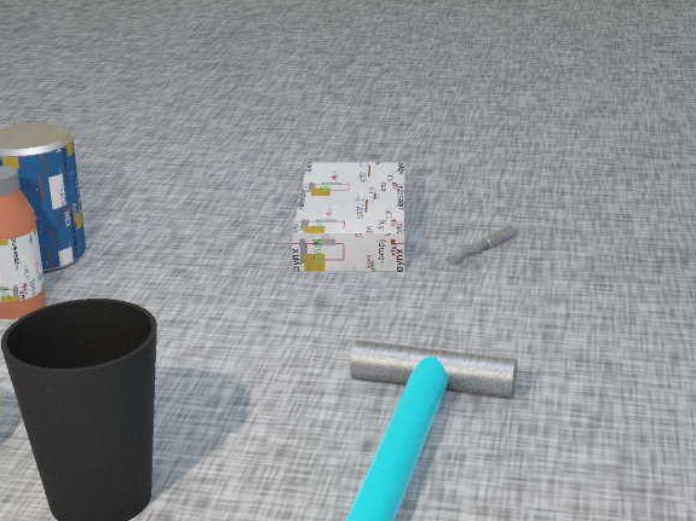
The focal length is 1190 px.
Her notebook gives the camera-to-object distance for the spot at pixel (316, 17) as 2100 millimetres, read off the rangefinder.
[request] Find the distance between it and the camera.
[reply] 2100 millimetres.
